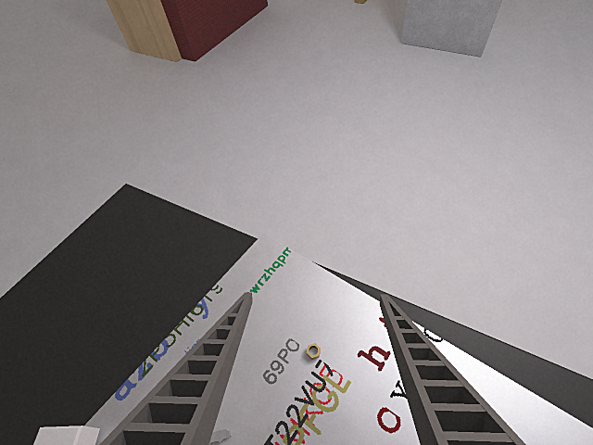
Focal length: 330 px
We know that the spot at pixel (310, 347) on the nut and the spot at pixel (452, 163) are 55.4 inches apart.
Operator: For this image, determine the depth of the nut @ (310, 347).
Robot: 11.2 inches from the camera.
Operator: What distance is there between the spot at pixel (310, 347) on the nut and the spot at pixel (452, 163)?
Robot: I get 55.4 inches.
